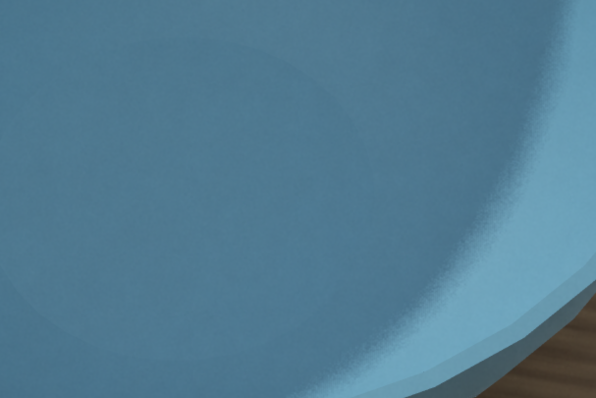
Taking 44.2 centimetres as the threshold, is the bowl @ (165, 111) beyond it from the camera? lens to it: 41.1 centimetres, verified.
no
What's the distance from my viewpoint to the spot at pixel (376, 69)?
approximately 41.3 centimetres
